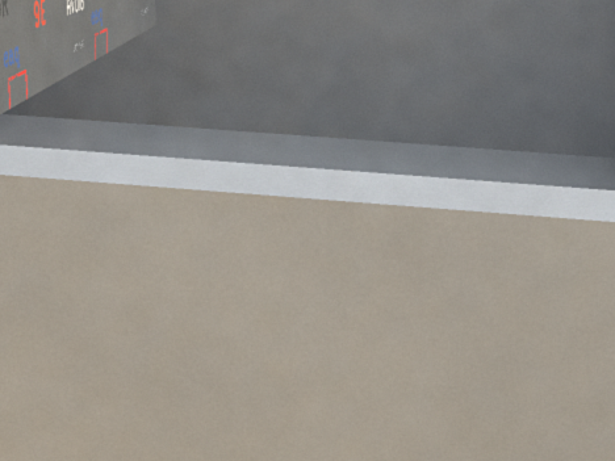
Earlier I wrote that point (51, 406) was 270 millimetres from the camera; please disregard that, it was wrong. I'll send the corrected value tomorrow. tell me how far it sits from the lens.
328 millimetres.
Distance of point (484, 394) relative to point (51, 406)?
85 millimetres.
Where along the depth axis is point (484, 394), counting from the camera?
315 millimetres.
